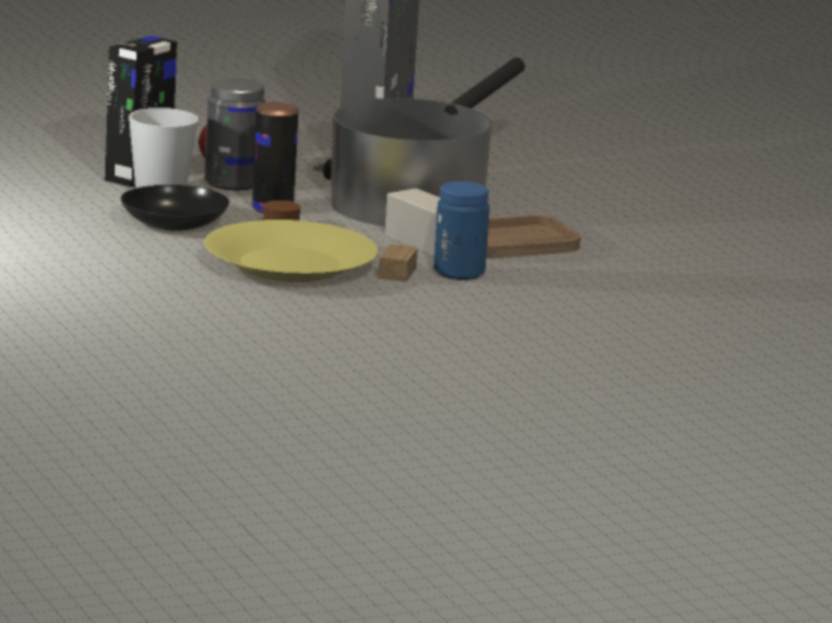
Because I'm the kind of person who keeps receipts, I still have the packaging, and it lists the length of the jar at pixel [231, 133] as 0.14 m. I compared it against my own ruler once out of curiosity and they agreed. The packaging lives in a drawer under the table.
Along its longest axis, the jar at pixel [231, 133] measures 0.14 m.
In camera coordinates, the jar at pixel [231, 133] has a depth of 4.4 m.
